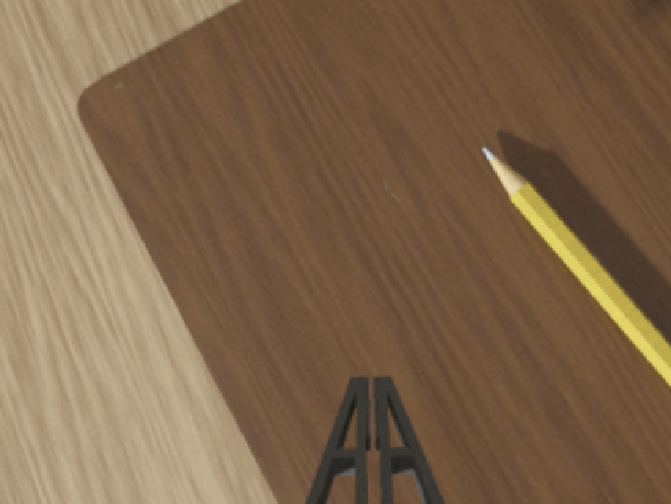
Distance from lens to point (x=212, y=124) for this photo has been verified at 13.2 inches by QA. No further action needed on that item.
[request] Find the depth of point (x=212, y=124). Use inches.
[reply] 13.2 inches.
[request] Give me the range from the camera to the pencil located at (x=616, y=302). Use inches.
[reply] 11.3 inches.
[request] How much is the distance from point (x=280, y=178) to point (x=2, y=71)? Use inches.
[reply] 7.2 inches.
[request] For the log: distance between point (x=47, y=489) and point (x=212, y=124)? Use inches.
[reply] 8.5 inches.
